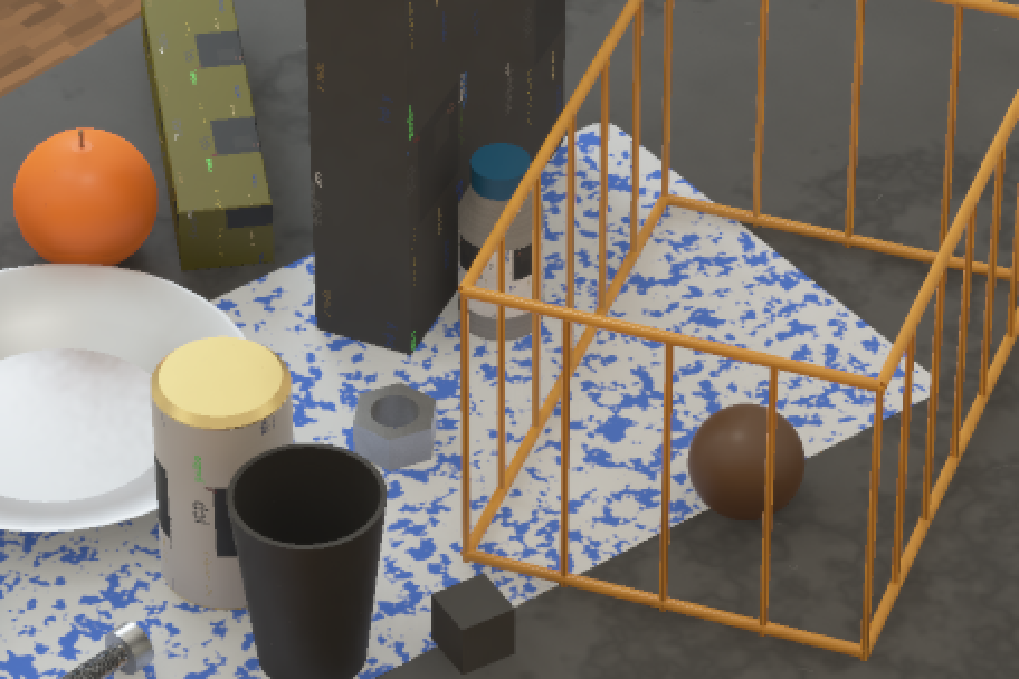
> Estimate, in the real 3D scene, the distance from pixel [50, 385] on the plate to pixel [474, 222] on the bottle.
0.23 m
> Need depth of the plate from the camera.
2.62 m
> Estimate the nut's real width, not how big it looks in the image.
0.04 m
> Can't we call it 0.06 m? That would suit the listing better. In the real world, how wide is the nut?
0.04 m
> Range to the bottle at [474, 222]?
2.6 m
